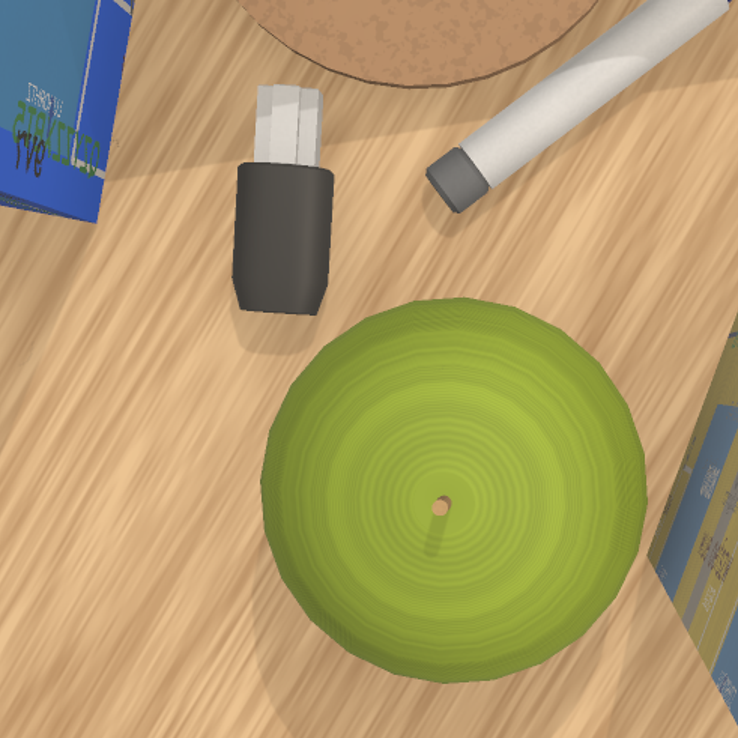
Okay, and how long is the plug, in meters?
0.043 m.

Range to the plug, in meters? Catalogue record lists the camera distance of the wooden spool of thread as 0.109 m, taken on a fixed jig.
The depth is 0.317 m.

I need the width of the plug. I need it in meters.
Somewhere near 0.018 m.

